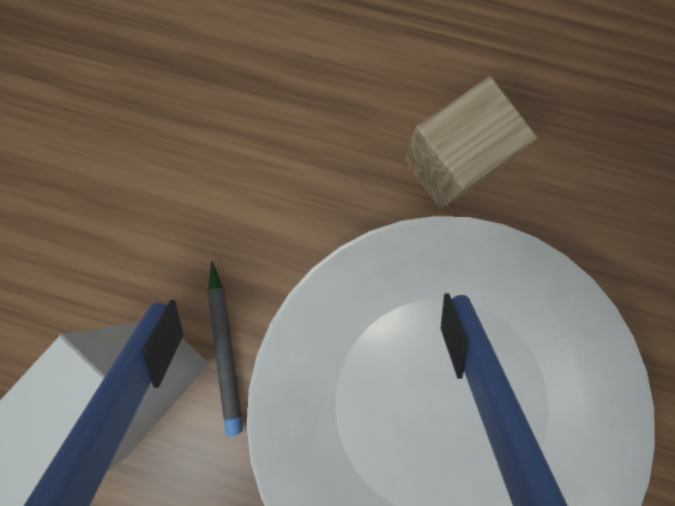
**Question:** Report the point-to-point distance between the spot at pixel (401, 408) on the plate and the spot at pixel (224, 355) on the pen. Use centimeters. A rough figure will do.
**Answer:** 10

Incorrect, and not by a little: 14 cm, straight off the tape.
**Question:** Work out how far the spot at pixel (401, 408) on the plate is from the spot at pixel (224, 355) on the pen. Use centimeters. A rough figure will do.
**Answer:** 14

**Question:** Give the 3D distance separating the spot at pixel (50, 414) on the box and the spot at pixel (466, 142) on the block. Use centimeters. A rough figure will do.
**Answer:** 28

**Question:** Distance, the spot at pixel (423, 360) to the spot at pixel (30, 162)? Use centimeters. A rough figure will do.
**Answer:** 36

